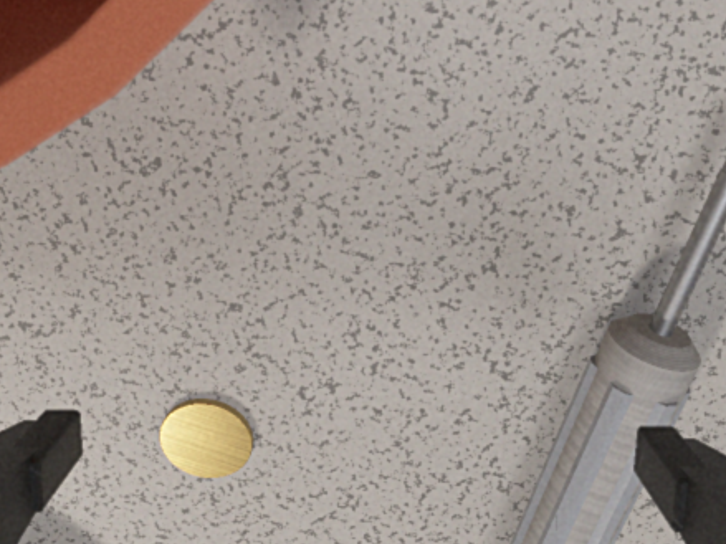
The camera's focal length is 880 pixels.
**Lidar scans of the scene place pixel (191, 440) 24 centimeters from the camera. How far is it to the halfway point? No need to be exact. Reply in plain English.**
That comes to 12 centimeters.

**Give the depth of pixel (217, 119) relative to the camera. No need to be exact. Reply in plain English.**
The camera is separated from pixel (217, 119) by 20 centimeters.

